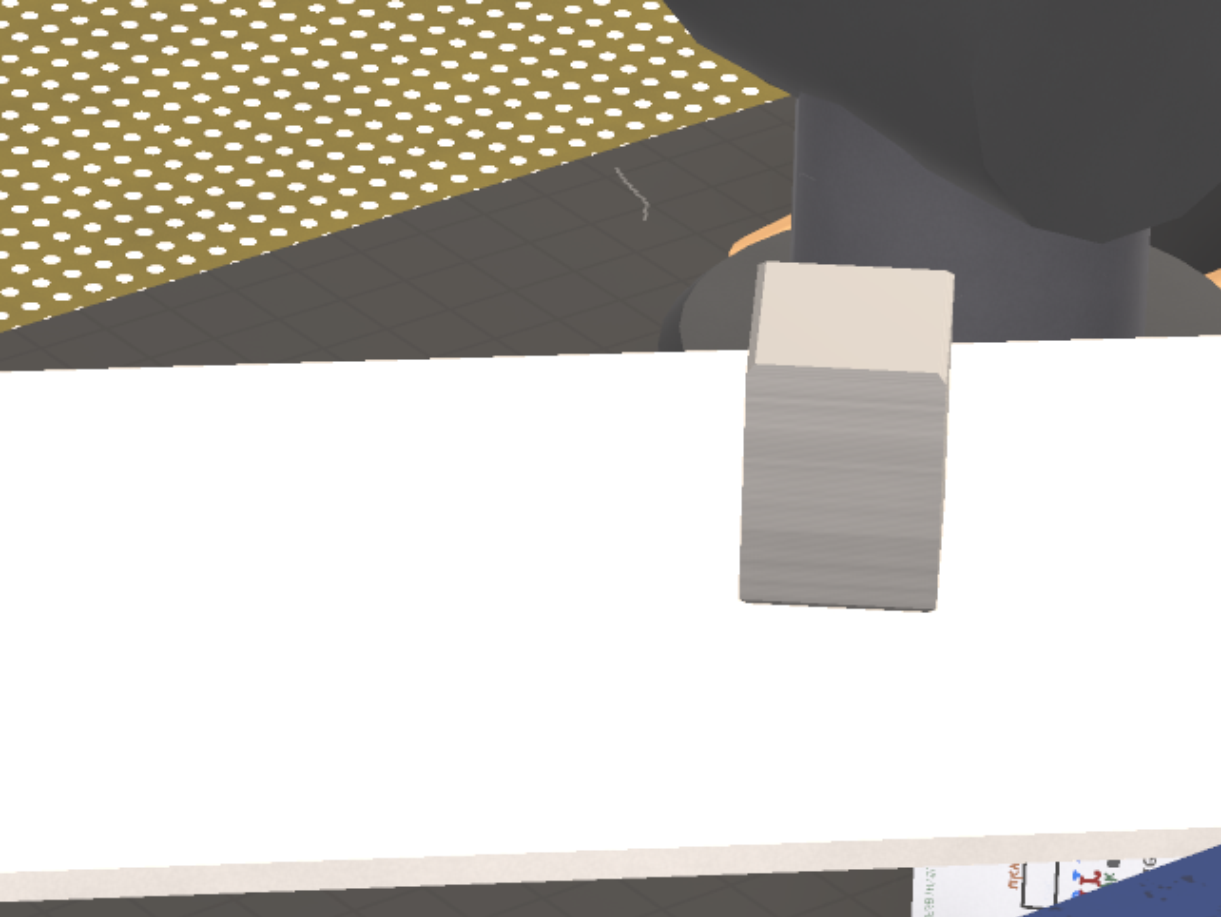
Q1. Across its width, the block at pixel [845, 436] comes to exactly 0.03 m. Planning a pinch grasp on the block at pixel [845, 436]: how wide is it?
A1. 0.03 m, going by the figure you gave.

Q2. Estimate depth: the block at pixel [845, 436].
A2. It's 1.6 m away.

